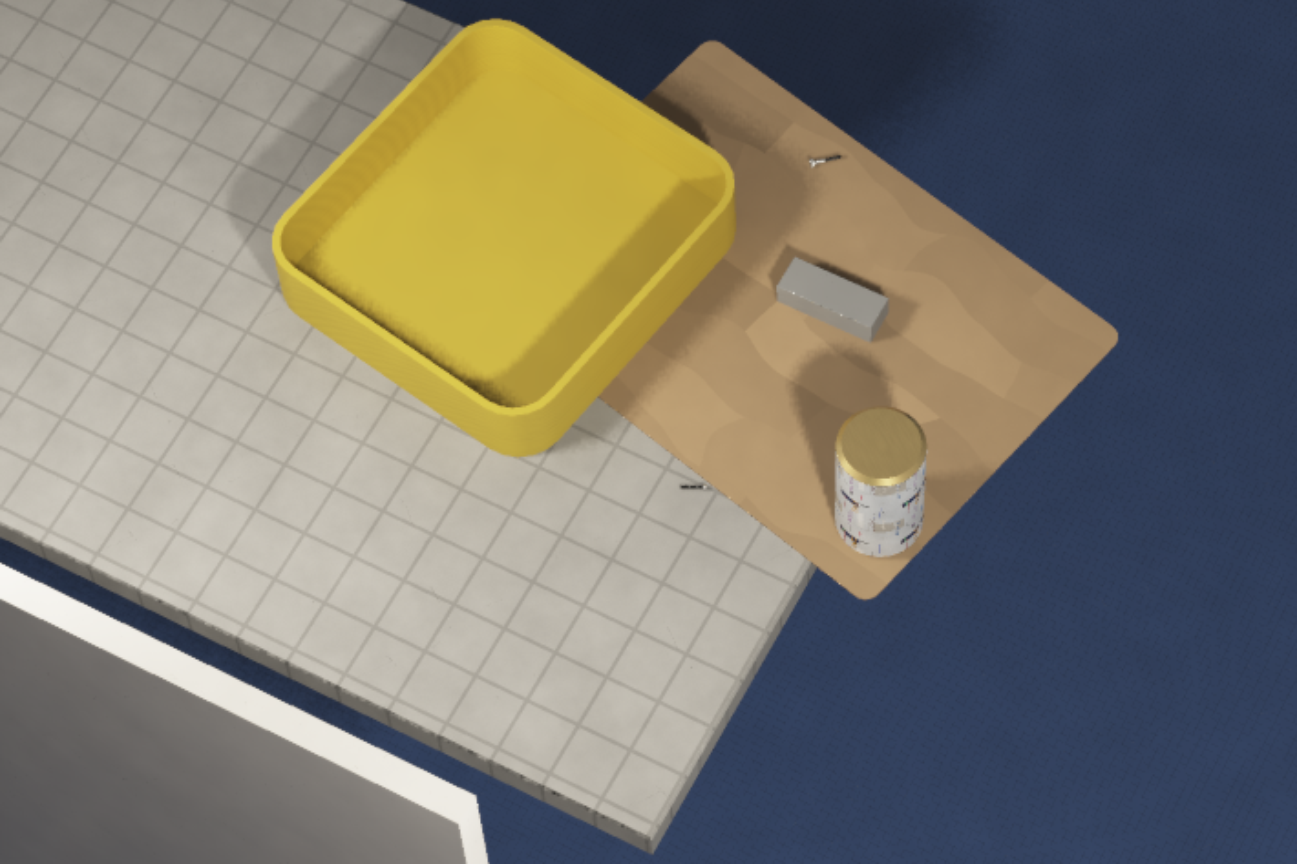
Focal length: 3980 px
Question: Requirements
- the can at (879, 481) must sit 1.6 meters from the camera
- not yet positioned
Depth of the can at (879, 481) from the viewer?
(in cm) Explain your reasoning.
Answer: Real size ≈ 6.4 cm
Edges: (835, 481), (923, 481)
Apparent size = 923 − 835 = 88 px
Distance = focal length × real size / apparent size = 3980 × 6.4 / 88 = 289.5 cm
